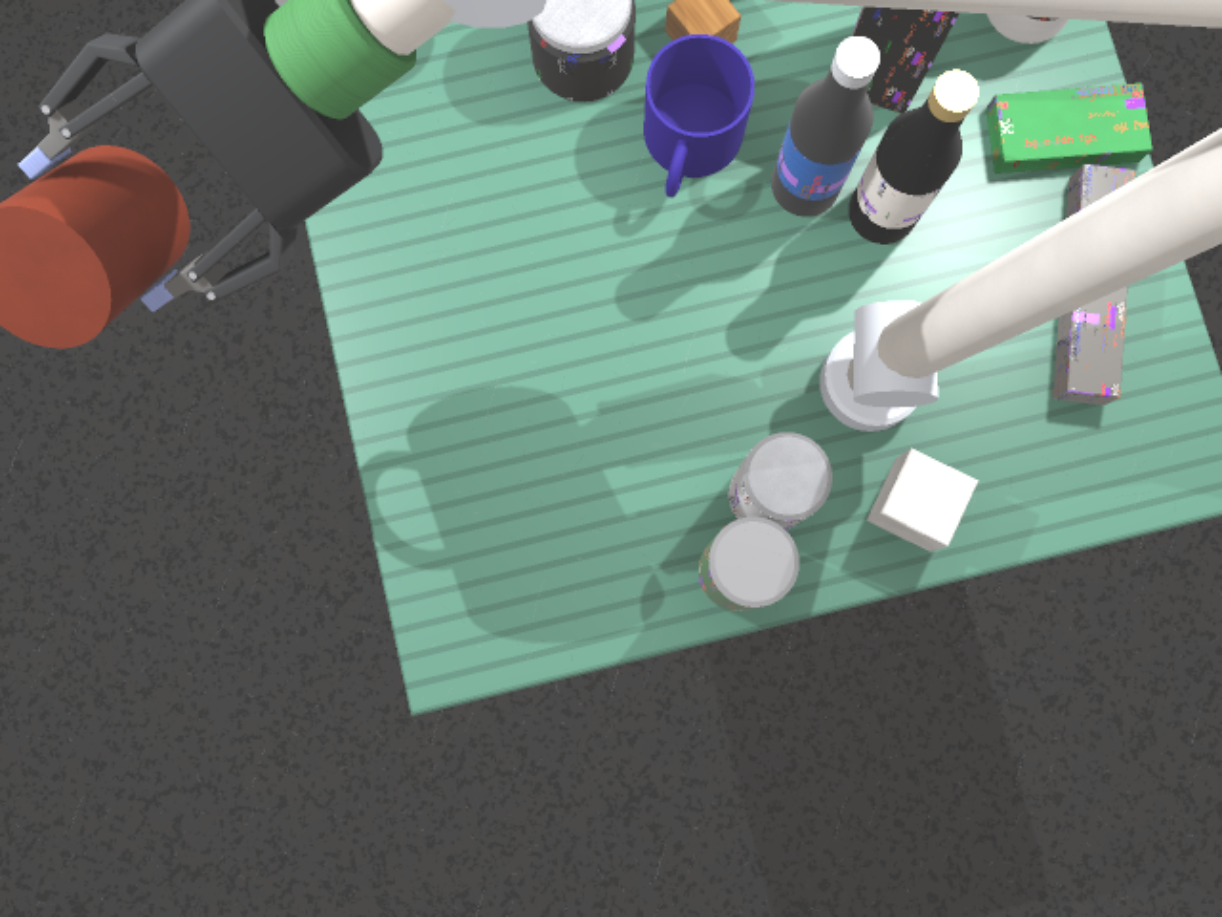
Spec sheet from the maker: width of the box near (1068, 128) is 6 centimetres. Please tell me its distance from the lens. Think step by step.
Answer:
Physical span ≈ 6.0 cm, as given
Opposite edges: (1066, 90), (1072, 167)
Span in pixels = sqrt((1072 - 1066)^2 + (167 - 90)^2) = 77 px
Focal length ≈ 1220 px
Depth = focal length * physical span / span in pixels = 1220 * 6.0 / 77 = 95.1 cm
